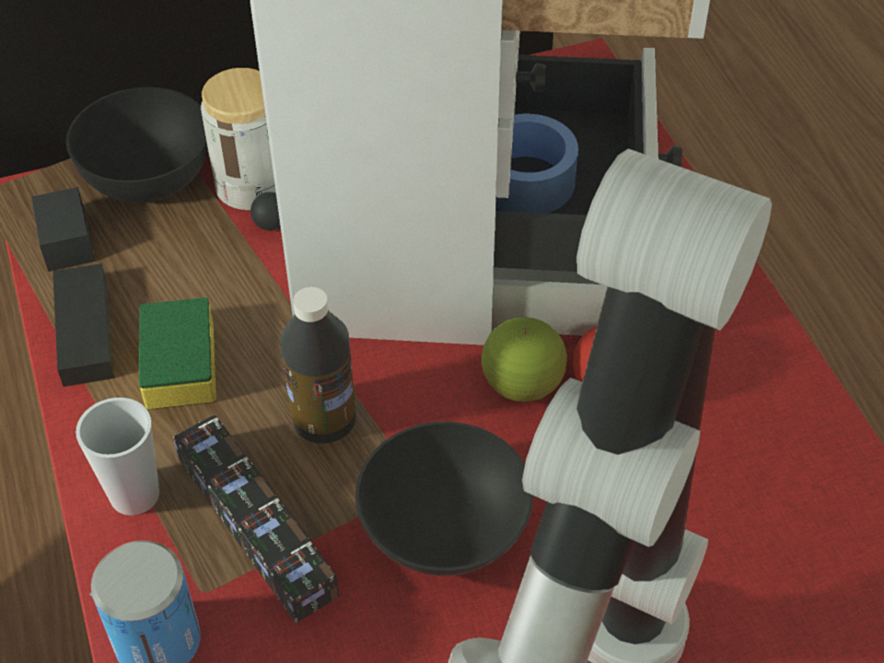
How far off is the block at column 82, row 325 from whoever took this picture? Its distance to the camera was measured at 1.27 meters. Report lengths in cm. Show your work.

Depth = 127.0 cm (from the question)
So the depth is 127.0 cm.
